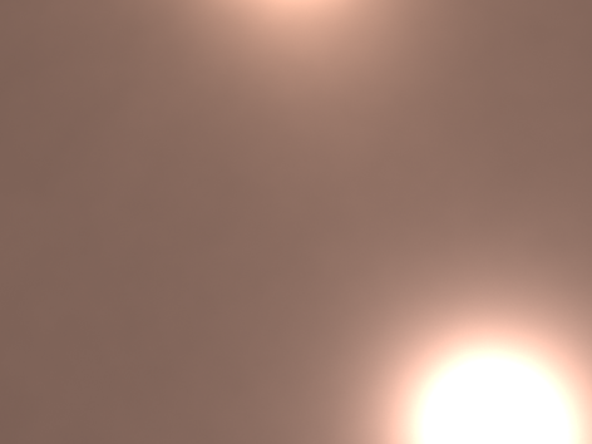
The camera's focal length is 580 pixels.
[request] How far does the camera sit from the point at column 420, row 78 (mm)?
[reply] 306 millimetres
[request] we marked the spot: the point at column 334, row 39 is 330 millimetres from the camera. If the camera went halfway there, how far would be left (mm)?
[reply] 165 millimetres
